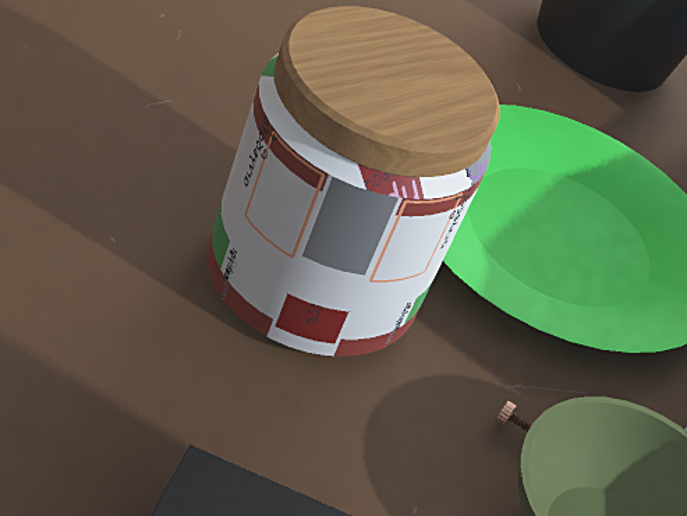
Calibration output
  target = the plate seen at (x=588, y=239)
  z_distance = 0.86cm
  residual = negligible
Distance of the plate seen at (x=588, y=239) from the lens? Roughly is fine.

It looks closer to 61cm, so I'd double-check that 0.86cm.

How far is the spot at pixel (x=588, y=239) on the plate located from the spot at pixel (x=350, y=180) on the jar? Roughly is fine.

20cm

